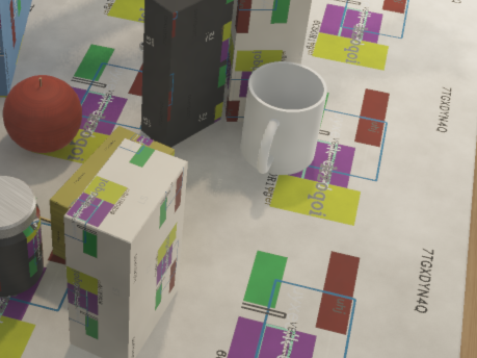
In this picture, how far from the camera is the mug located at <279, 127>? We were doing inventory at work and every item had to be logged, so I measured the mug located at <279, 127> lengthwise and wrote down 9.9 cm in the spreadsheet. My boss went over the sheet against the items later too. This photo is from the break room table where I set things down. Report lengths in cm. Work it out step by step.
Physical span = 9.9 cm, as given
Edges: (276, 174), (291, 62)
Span in the image = √((291 - 276)² + (174 - 62)²) = 113 px
Focal length ≈ 980 px
Depth = focal length × physical span / span in the image = 980 × 9.9 / 113 = 85.9 cm
